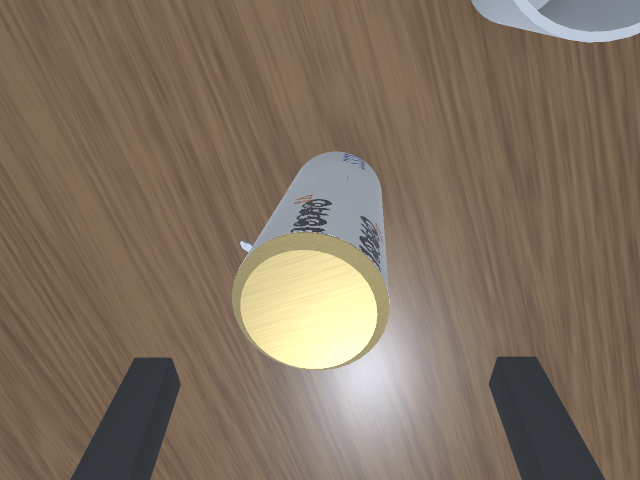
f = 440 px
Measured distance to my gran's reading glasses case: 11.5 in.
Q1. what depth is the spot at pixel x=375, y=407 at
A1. about 12.9 in

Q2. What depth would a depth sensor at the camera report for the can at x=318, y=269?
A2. about 5.4 in

